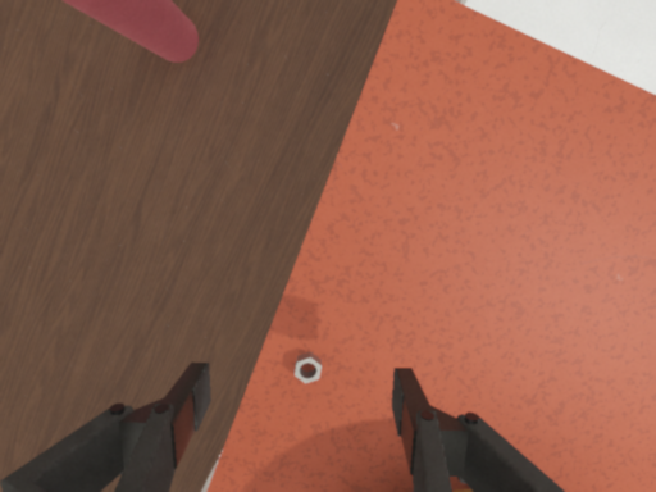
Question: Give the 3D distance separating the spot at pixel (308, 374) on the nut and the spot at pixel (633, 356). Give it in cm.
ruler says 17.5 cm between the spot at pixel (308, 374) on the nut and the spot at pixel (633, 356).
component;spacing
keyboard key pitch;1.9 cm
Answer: 17.5 cm

